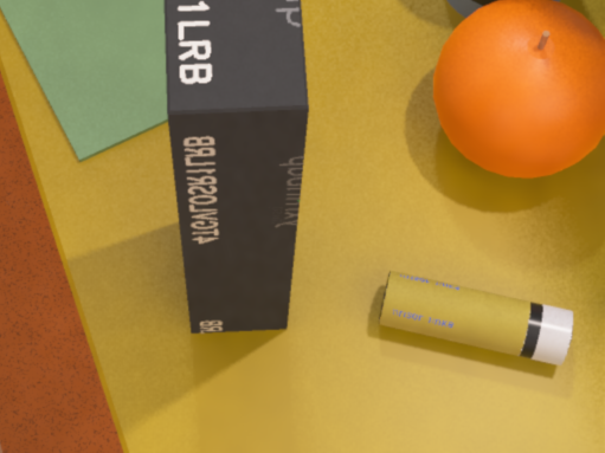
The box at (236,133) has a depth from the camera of 0.38 m.
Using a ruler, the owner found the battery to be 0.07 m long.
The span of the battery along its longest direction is 0.07 m.
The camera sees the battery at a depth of 0.53 m.
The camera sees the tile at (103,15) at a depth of 0.6 m.
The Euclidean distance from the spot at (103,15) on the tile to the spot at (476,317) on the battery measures 0.2 m.
